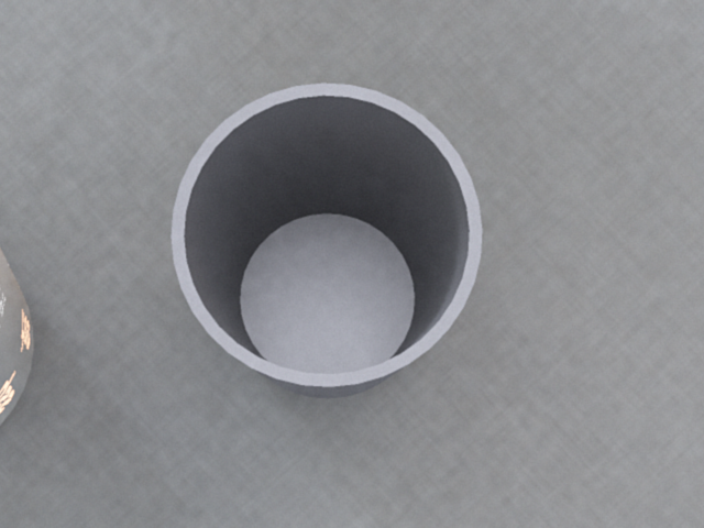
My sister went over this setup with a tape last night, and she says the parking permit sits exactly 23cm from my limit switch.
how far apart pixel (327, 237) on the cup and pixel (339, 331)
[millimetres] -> around 25 millimetres
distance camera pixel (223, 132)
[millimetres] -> around 741 millimetres
